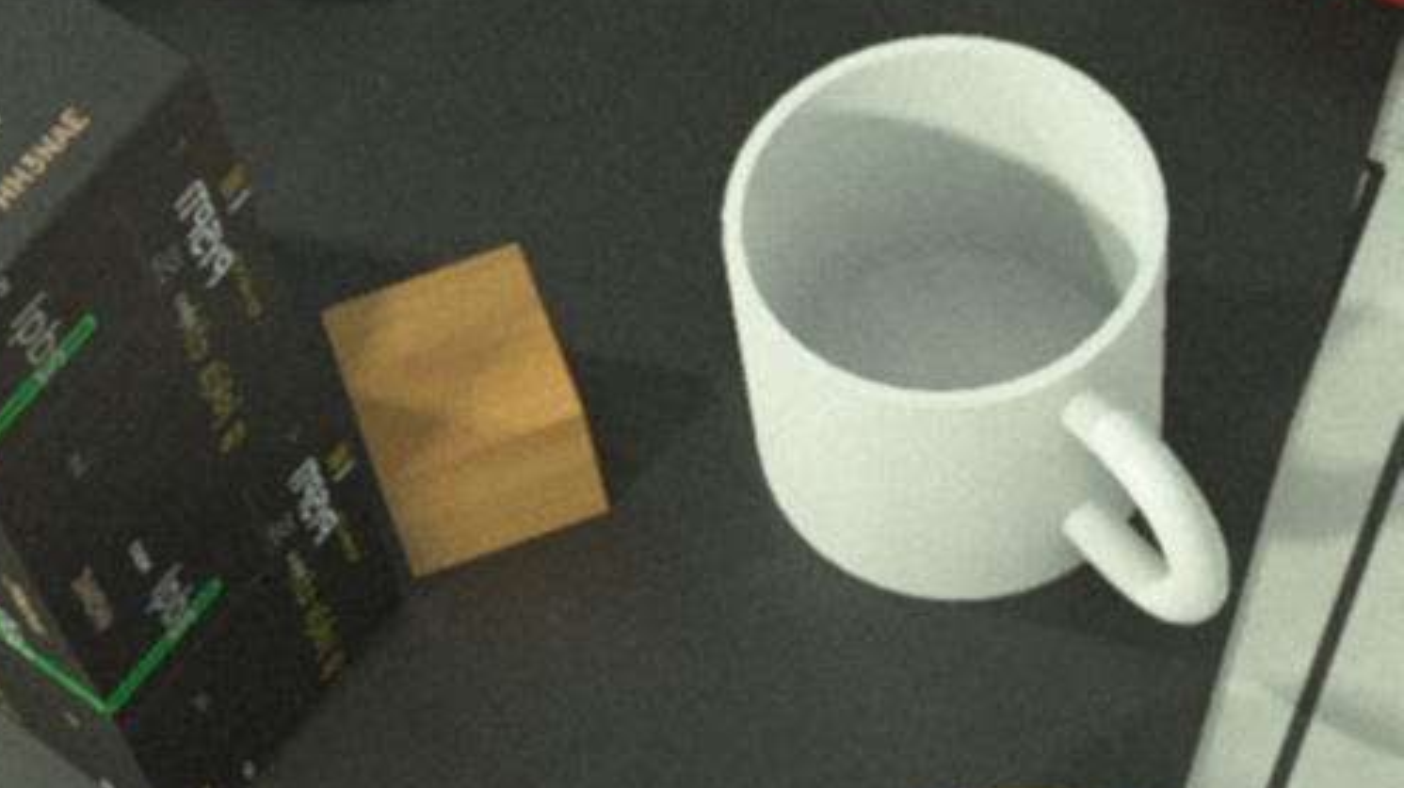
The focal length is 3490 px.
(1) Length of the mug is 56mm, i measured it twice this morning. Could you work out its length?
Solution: 56mm
